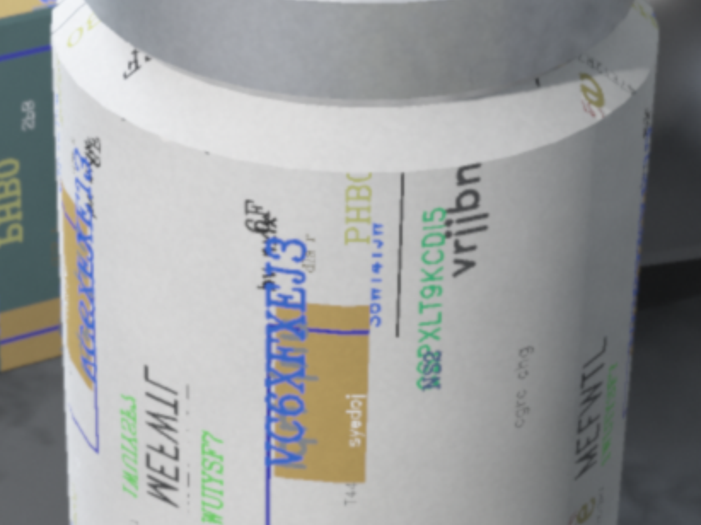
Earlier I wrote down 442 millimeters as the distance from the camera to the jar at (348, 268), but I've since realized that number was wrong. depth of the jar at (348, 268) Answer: 314 millimeters.
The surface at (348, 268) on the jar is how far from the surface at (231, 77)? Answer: 24 millimeters.
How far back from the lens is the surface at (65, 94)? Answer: 328 millimeters.
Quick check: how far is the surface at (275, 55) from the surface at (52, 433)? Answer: 131 millimeters.
